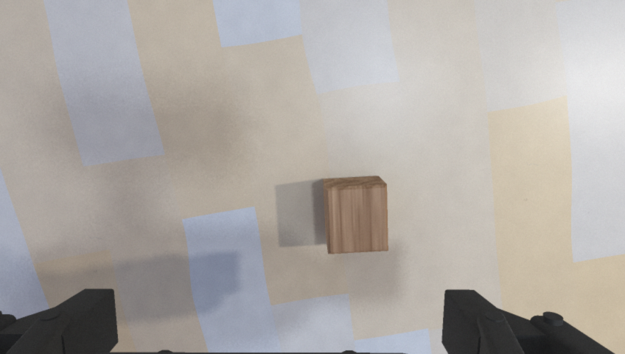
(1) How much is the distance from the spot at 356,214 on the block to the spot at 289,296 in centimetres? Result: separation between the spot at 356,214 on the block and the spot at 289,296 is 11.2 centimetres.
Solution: 11.2 centimetres
